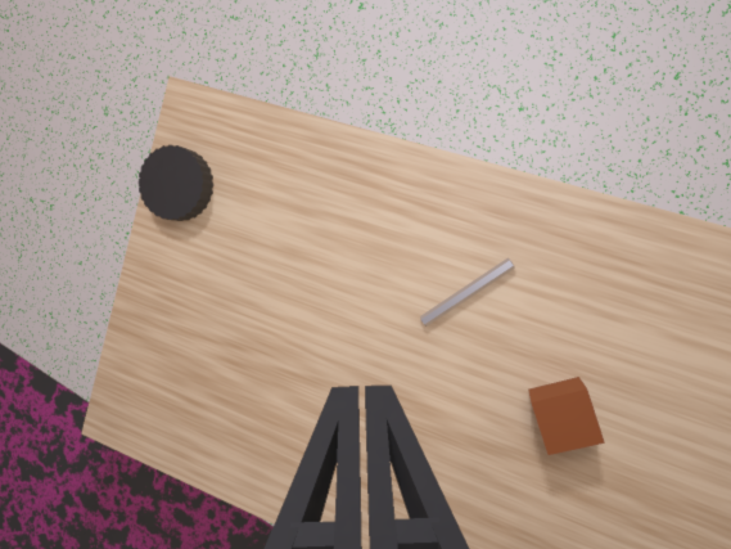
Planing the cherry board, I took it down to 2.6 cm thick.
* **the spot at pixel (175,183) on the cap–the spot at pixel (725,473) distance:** 43.6 cm
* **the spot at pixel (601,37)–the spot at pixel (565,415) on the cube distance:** 24.5 cm
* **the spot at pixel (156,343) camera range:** 43 cm
